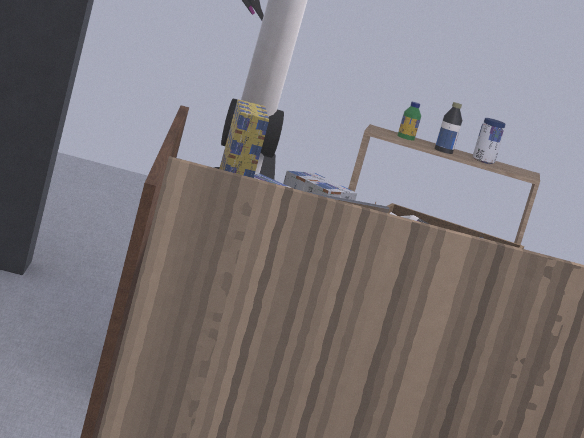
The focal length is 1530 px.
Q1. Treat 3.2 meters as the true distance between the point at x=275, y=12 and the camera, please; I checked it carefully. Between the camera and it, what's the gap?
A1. 3.2 meters

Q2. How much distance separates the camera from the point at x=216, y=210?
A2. 2.4 meters

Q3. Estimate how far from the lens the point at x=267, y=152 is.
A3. 3.29 meters

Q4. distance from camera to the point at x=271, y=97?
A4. 3.26 meters

